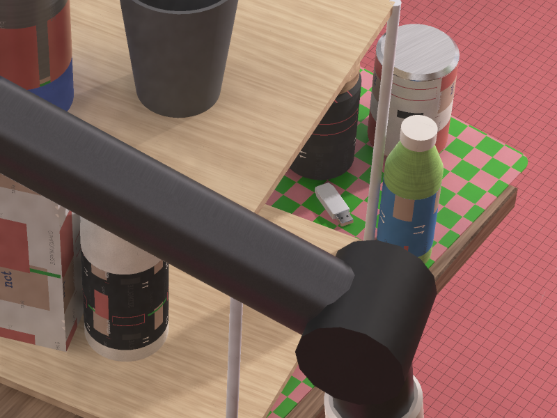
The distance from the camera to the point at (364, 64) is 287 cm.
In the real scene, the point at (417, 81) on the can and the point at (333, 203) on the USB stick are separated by 13 cm, point to point.
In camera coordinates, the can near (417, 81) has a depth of 173 cm.
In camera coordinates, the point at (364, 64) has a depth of 287 cm.
